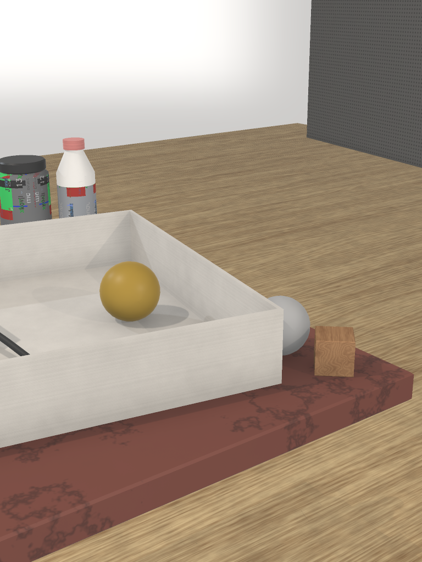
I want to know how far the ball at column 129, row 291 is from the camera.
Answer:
34 inches
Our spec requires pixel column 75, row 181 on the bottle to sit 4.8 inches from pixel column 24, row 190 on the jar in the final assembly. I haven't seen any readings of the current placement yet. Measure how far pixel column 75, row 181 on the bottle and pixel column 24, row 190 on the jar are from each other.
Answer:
2.8 inches
